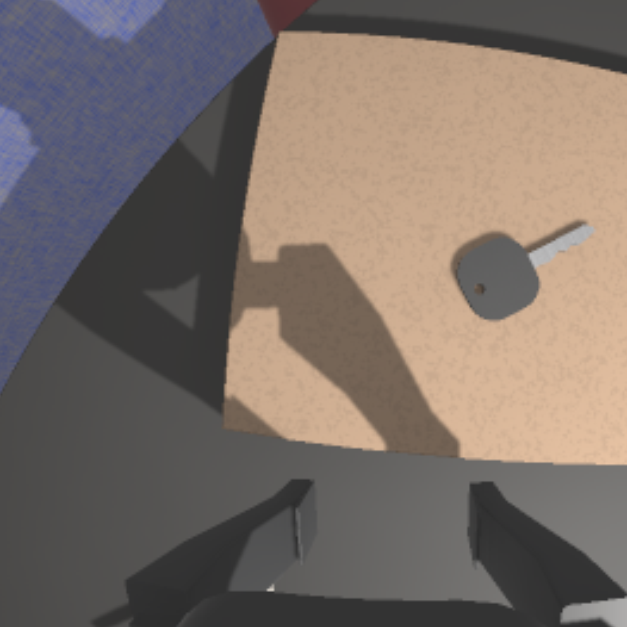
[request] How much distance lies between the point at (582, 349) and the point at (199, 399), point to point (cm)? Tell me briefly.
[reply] Close to 16.8 cm.
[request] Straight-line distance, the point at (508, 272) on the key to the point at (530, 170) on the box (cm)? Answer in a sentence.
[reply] My estimate is 4.2 cm.
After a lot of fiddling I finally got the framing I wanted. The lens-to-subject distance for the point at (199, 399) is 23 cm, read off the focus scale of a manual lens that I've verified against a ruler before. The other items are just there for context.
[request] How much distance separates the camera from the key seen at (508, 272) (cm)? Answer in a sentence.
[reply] The depth is 17 cm.
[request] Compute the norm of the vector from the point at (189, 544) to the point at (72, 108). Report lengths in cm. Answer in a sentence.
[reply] It comes to 61.9 cm.
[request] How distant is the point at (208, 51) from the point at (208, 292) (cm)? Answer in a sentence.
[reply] I get 60.9 cm.
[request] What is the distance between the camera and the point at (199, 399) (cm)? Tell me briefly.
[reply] From what you told me, 23 cm.
